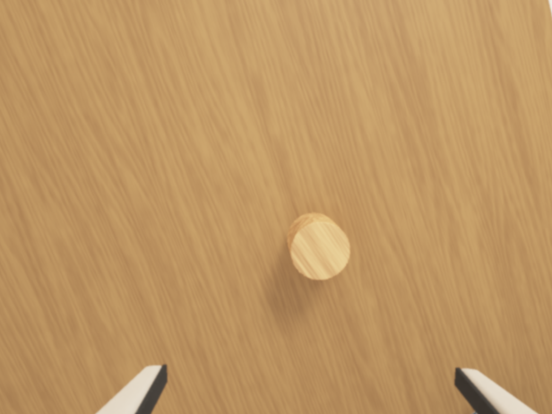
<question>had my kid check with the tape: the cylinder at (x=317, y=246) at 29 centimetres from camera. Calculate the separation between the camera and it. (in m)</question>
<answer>0.29 meters.</answer>
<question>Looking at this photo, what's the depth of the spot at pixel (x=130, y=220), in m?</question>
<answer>0.326 meters.</answer>
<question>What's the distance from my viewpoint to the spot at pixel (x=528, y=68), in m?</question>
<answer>0.319 meters.</answer>
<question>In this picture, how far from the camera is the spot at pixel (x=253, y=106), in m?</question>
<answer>0.316 meters.</answer>
